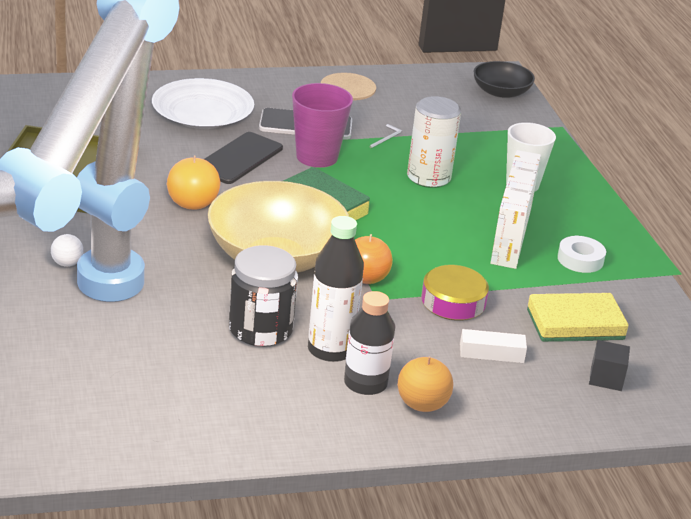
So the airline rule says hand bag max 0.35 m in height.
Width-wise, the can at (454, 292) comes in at 0.08 m.
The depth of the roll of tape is 2 m.
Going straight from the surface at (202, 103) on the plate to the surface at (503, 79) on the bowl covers 0.52 m.
